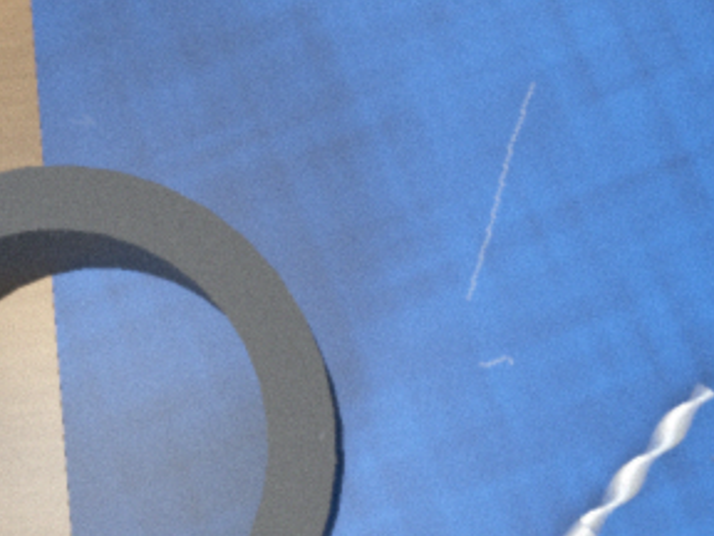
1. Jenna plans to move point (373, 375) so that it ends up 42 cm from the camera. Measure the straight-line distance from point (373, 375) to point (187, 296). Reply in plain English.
It comes to 4 cm.
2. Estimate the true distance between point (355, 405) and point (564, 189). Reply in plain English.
I'd say 6 cm.
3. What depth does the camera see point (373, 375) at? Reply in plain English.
Roughly 33 cm.
